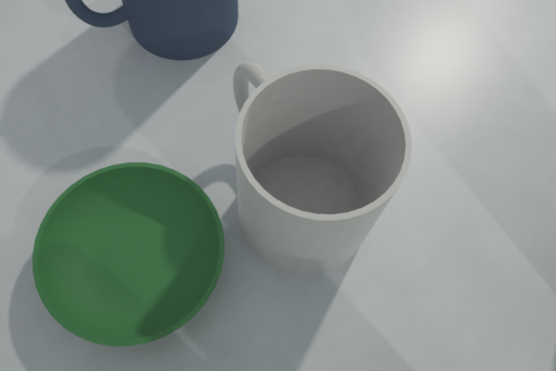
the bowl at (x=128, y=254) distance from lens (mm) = 336
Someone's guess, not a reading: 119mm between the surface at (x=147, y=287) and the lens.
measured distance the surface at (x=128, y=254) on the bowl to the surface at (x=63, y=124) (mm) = 112
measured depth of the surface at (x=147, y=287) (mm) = 328
